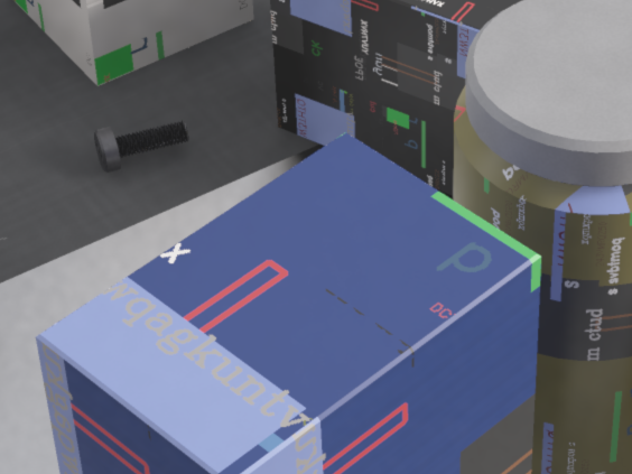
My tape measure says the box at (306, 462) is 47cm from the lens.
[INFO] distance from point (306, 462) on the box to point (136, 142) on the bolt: 32.6cm
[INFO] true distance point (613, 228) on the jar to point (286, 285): 10.9cm
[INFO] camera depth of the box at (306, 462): 47cm
